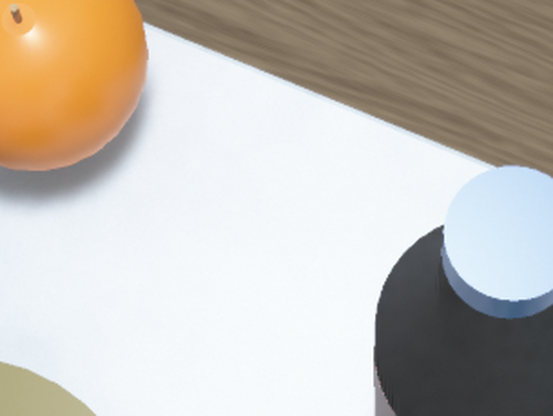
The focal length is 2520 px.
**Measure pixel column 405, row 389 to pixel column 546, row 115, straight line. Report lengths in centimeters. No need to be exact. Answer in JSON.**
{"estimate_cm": 114}

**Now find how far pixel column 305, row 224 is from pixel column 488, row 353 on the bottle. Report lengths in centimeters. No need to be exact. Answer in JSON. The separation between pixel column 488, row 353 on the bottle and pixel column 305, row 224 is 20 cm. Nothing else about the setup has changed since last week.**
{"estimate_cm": 20}

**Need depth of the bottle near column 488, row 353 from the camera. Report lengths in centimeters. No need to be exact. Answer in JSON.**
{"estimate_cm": 58}

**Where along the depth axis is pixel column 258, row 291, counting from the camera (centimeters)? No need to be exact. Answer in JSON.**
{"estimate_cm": 77}

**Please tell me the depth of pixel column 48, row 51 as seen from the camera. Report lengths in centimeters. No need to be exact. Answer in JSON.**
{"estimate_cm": 72}

